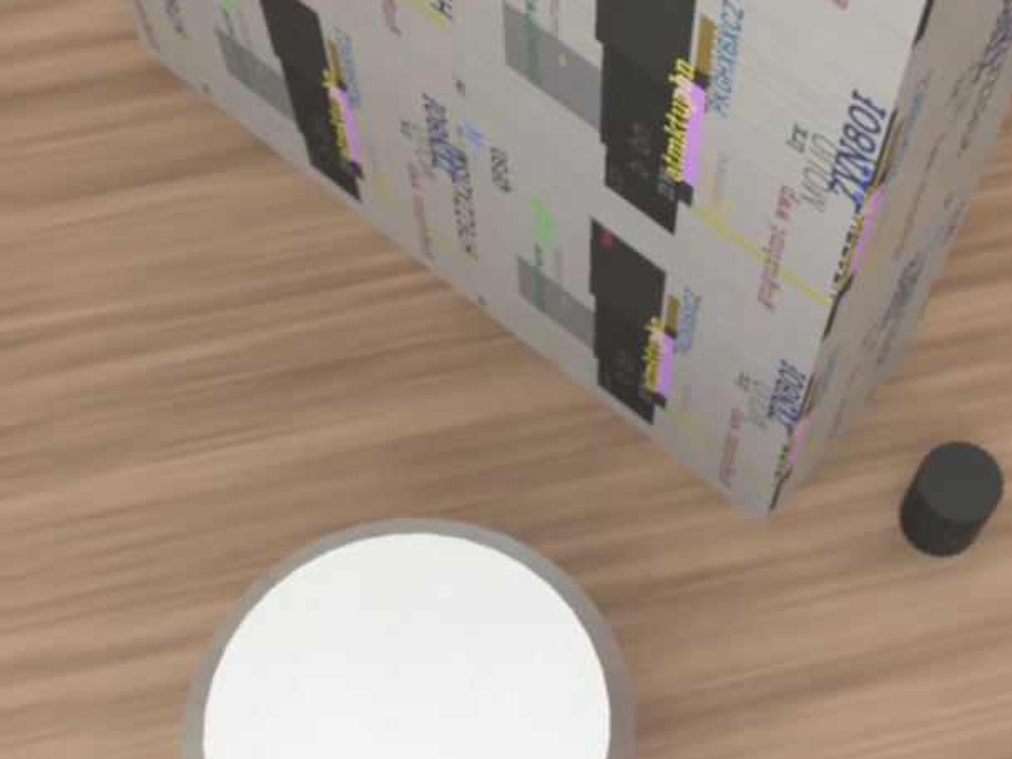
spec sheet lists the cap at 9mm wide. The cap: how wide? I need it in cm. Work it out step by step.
Physical span = 0.9 cm, as given
There's nothing to calculate: the width is 0.9 cm.
